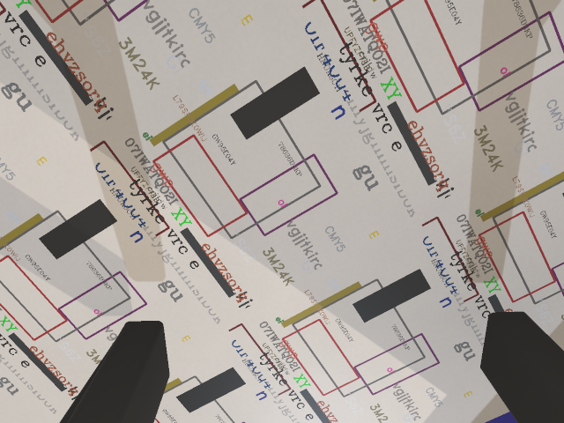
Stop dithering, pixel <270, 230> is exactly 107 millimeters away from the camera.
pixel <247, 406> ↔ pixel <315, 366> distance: 24 millimeters
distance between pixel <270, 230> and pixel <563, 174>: 72 millimeters
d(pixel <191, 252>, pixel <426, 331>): 68 millimeters
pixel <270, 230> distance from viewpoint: 107 millimeters
